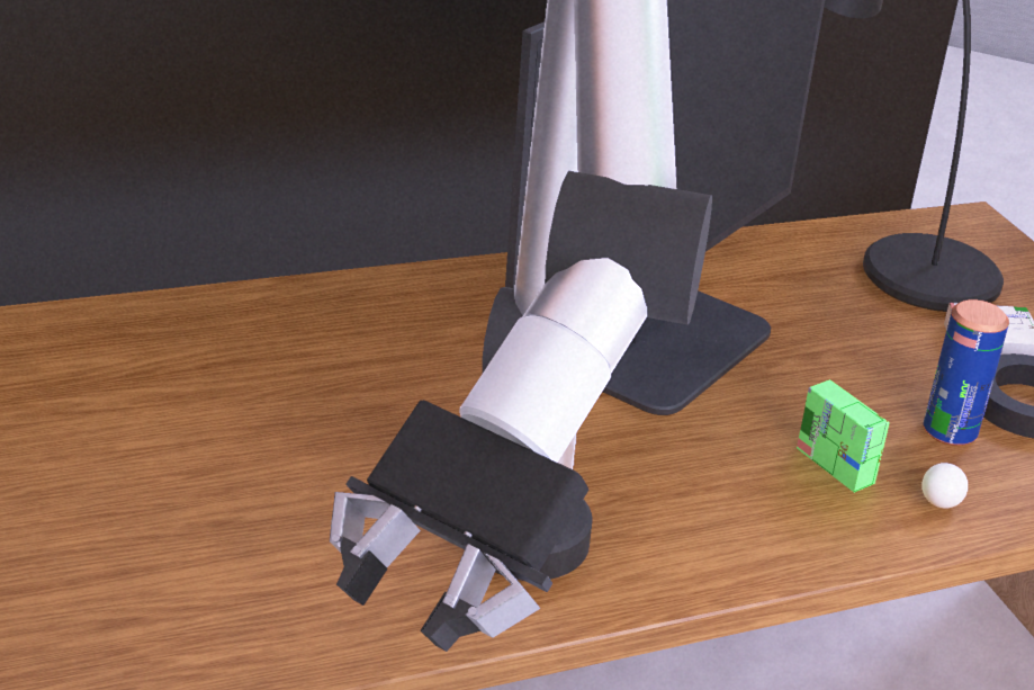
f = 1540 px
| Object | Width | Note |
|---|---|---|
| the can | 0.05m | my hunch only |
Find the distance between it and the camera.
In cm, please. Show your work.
Actual size ~ 5.2 cm
Endpoints: (937, 365), (992, 379)
Size in pixels = sqrt((992 - 937)**2 + (379 - 365)**2) = 57 px
Depth = focal length * actual size / size in pixels = 1540 * 5.2 / 57 = 140.5 cm
